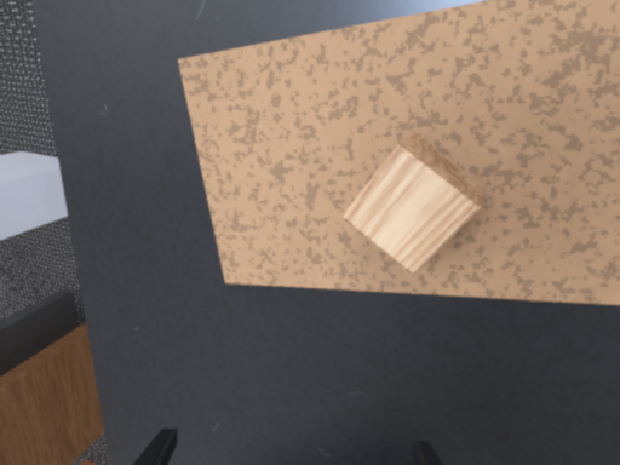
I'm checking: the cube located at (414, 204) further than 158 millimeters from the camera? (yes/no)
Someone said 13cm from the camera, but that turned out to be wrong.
No.
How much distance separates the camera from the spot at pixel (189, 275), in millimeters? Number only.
256
